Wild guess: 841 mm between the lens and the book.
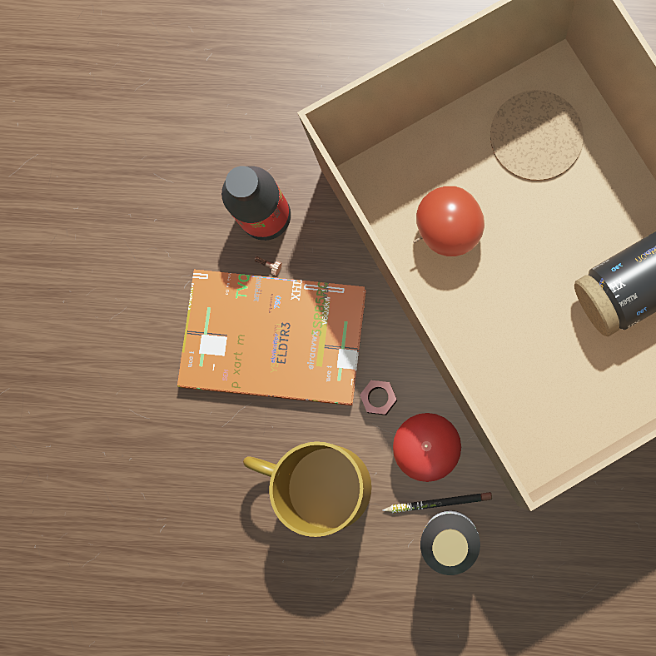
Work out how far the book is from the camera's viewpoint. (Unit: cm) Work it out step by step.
Actual size ~ 11.9 cm
Edges: (265, 395), (277, 278)
Size in the image = sqrt((277 - 265)**2 + (395 - 278)**2) = 118 px
Focal length ~ 1010 px
Distance = focal length * actual size / size in the image = 1010 * 11.9 / 118 = 101.9 cm
